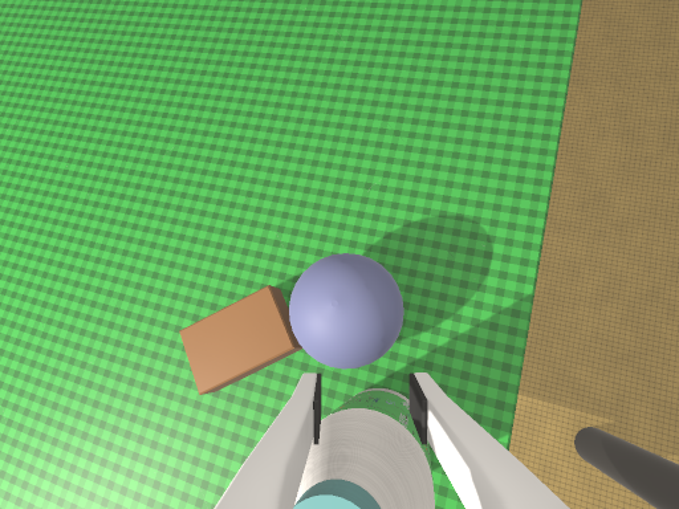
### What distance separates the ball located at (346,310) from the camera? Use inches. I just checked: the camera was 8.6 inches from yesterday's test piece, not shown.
7.6

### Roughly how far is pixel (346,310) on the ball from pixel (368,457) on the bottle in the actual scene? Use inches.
3

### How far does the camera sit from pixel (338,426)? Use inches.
5.6

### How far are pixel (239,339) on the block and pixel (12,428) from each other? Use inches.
7.9

